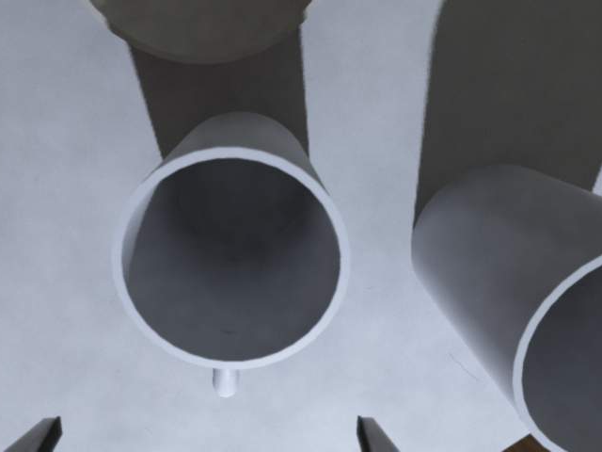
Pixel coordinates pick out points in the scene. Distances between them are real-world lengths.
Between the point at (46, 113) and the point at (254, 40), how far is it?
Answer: 11.1 cm
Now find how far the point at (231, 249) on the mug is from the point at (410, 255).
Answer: 9.8 cm
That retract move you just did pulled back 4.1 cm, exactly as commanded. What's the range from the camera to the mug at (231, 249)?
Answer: 26.1 cm
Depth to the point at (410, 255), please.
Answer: 28.2 cm
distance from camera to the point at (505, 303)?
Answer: 18.1 cm
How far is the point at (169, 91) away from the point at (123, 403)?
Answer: 18.4 cm
